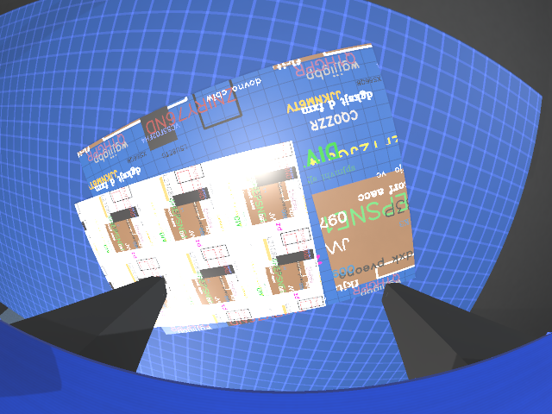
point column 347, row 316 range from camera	0.333 m.
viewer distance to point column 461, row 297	0.326 m.
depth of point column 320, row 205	0.285 m.
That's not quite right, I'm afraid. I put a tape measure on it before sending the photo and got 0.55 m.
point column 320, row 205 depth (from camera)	0.55 m.
